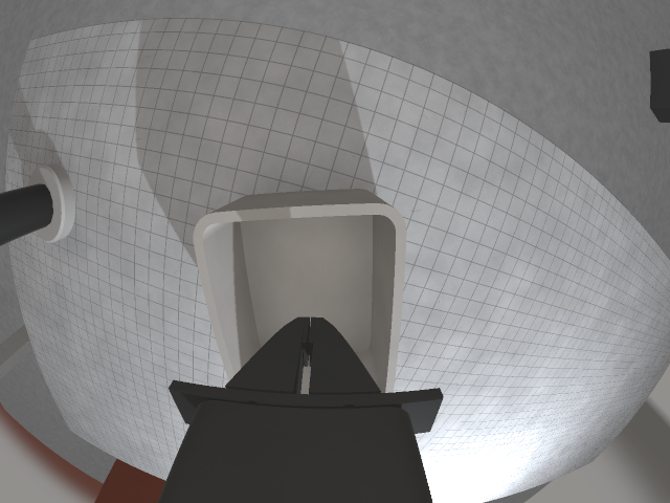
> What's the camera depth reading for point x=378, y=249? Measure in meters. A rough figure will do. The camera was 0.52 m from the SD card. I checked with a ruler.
It's about 0.21 m away.
